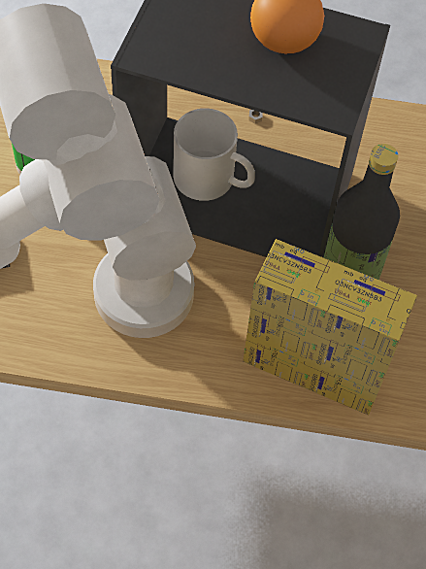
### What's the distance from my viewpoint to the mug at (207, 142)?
About 1.5 metres.

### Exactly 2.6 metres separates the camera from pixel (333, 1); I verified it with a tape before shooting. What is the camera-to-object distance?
2.6 metres.

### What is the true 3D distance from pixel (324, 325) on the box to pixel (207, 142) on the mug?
About 0.4 metres.

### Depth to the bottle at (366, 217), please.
About 1.2 metres.

